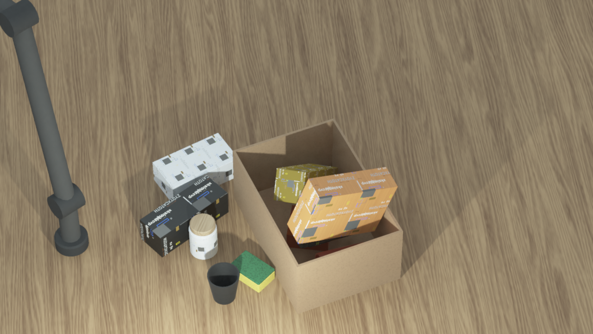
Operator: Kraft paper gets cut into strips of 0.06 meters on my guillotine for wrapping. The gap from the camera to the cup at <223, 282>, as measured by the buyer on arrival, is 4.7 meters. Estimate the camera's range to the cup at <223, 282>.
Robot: 4.7 meters
